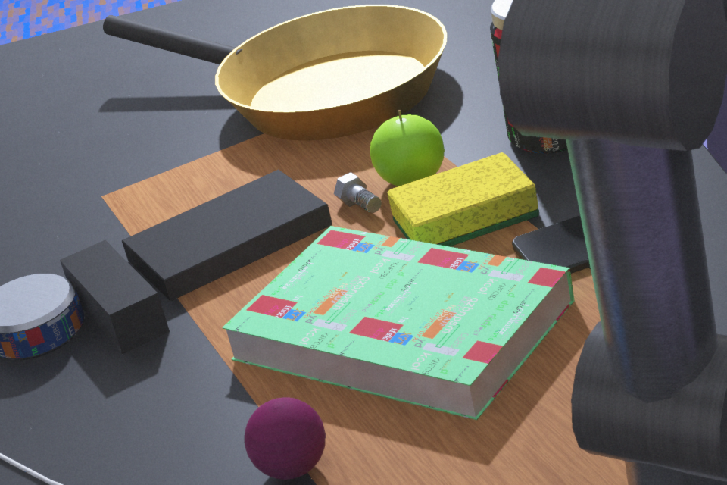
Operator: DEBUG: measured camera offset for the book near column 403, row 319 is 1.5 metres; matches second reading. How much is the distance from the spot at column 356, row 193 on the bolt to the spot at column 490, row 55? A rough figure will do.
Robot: 0.39 metres
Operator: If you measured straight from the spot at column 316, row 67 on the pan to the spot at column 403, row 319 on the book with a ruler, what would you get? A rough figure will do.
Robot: 0.7 metres
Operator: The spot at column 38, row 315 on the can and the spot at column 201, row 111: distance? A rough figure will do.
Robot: 0.53 metres
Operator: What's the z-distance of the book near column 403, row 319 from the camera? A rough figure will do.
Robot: 1.5 metres
